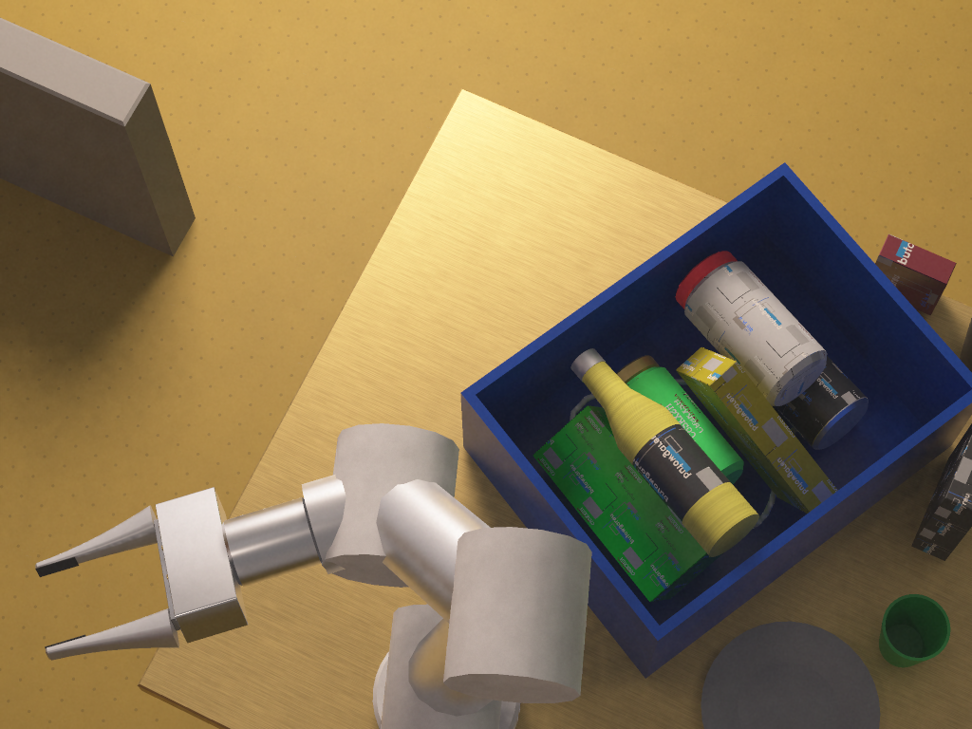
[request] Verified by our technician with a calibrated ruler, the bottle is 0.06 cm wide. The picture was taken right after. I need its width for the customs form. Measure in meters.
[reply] About 0.06 m, going by the photo. Is 0.06 cm a typo?
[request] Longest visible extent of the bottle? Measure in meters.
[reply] 0.24 m
